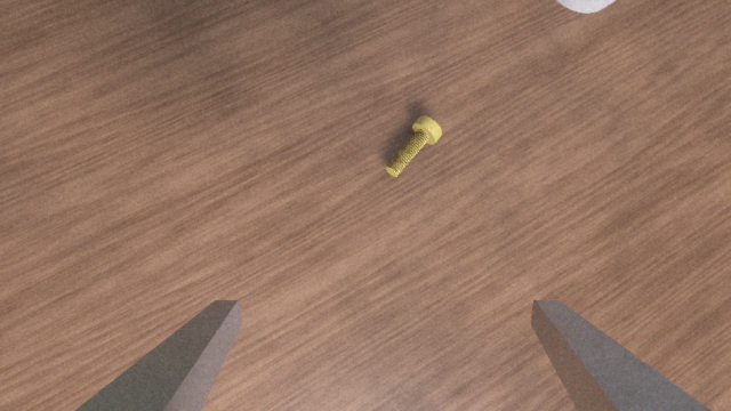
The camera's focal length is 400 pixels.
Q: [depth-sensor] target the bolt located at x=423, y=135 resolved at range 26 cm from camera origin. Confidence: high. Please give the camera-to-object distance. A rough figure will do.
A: 26 cm, going by the figure you gave.
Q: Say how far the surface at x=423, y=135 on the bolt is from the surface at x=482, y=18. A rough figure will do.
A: 11 cm
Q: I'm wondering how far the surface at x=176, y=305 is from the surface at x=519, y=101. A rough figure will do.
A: I get 27 cm.
